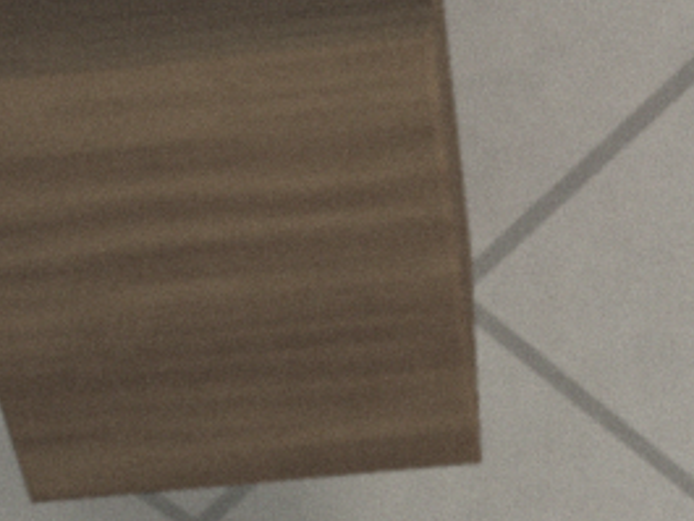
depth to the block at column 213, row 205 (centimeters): 8.8
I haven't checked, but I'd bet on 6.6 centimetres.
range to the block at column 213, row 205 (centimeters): 8.8
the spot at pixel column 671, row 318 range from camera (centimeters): 13.2
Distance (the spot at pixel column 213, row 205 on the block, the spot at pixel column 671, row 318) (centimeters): 6.3
